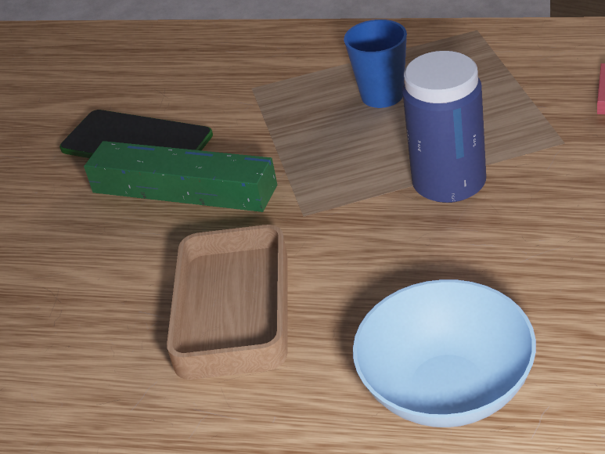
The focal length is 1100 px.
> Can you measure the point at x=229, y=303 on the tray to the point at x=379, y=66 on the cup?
31.7 cm
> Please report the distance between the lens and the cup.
115.8 cm
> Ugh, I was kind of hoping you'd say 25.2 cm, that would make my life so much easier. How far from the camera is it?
115.8 cm
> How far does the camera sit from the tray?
98.3 cm
